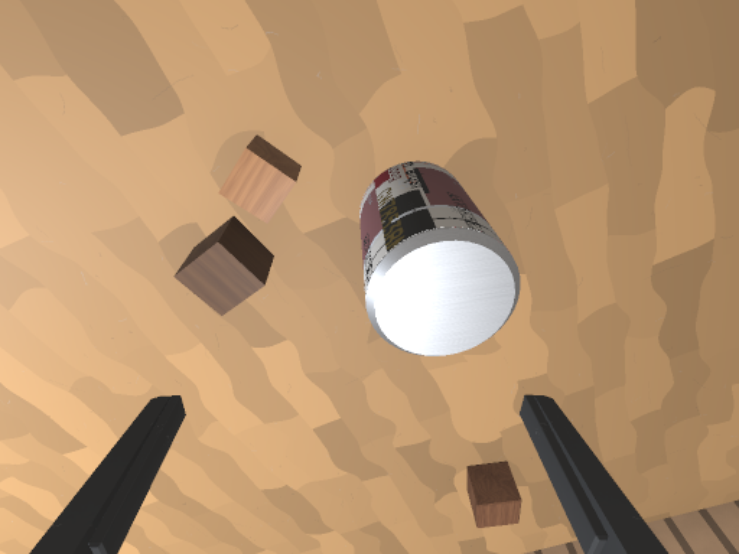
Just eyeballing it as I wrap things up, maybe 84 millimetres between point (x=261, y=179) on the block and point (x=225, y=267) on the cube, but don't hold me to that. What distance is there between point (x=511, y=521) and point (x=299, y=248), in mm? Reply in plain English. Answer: Straight line: 369 millimetres.
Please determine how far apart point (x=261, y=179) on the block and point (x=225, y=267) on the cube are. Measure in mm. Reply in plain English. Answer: Approximately 61 millimetres.
